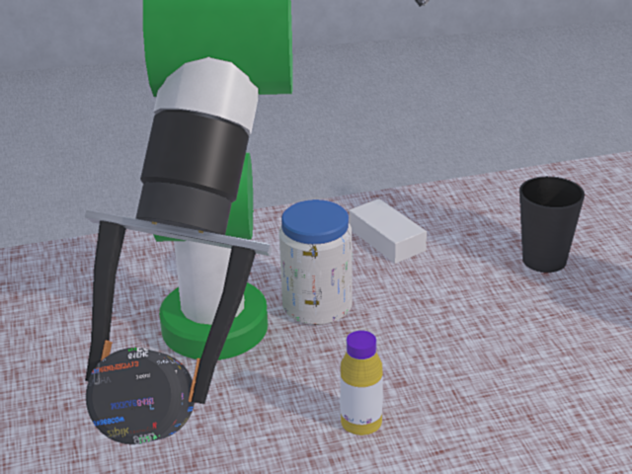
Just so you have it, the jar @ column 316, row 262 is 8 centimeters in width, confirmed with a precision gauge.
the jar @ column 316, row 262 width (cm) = 8
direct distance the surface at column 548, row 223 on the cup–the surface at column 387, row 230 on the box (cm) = 20
